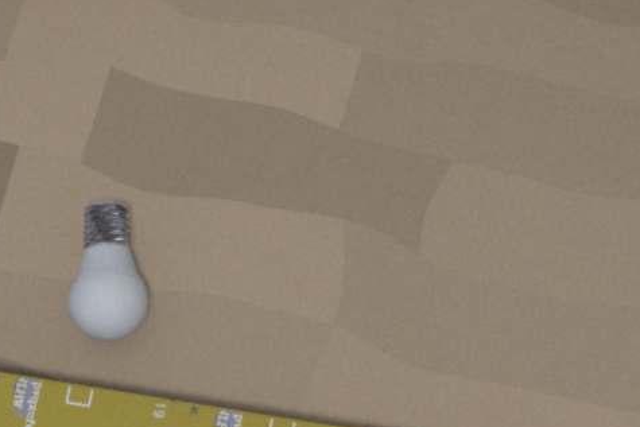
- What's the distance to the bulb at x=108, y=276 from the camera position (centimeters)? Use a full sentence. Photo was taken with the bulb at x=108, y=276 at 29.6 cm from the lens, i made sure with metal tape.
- Along the camera's viewing axis, the bulb at x=108, y=276 is 29.6 cm out.
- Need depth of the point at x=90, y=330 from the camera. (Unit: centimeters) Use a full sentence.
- Measured from the camera, the point at x=90, y=330 is 29.7 cm away.
